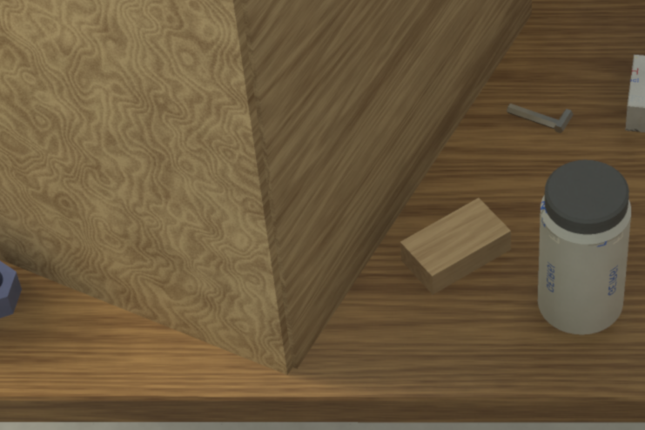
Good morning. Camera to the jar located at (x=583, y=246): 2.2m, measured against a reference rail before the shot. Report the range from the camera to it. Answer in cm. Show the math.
Distance = 220.0 cm (from the question)
Answer: 220.0 cm
